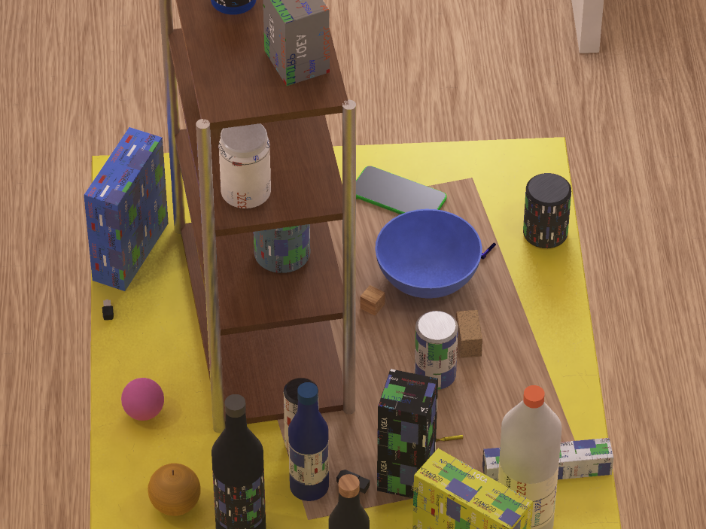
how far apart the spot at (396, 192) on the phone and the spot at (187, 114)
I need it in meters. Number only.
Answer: 0.61
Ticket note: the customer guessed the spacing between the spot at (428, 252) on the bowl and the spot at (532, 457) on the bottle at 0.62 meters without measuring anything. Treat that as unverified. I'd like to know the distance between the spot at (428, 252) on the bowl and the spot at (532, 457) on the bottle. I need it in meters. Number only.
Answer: 0.64
